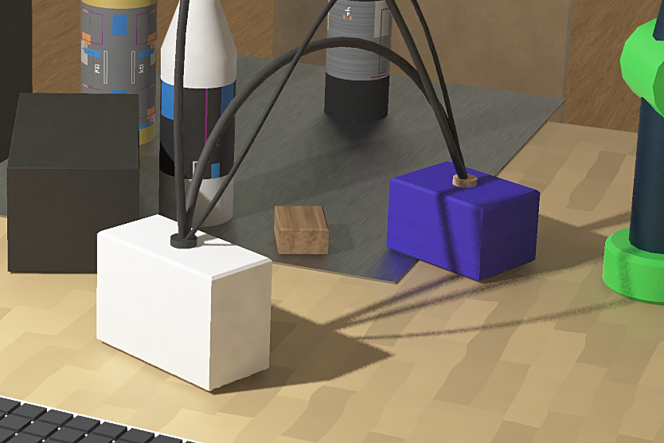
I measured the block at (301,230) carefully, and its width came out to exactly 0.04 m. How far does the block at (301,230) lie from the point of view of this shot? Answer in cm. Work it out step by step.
Physical size = 4.0 cm (given)
Opposite edges: (274, 230), (328, 230)
Apparent size = 328 - 274 = 54 px
Focal length: about 2110 px
Depth = focal length * physical size / apparent size = 2110 * 4.0 / 54 = 156.3 cm
